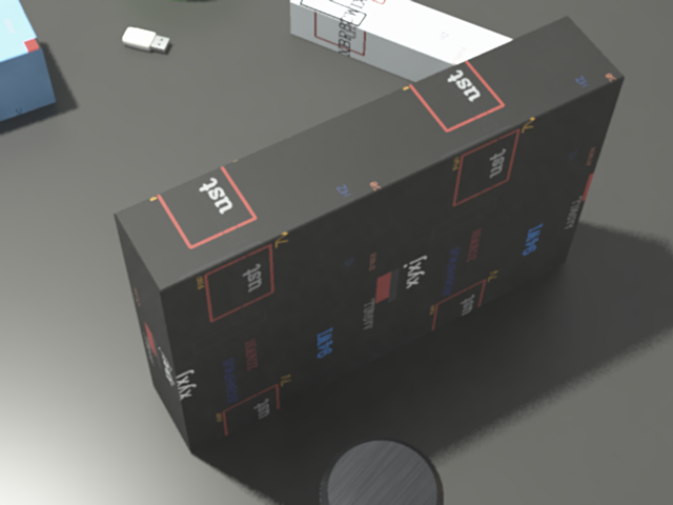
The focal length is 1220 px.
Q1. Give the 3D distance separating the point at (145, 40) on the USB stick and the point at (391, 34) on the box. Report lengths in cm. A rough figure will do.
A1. 20 centimetres

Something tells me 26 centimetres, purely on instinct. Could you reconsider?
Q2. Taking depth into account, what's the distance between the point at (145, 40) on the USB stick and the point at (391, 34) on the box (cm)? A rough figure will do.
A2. 20 centimetres

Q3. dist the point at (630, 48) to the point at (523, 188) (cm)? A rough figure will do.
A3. 30 centimetres

